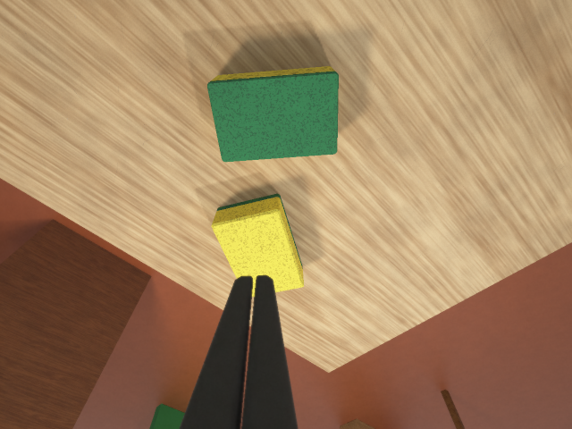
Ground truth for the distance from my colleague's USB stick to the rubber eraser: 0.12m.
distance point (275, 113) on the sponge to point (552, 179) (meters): 0.29
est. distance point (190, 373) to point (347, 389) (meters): 1.161
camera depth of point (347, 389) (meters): 2.287
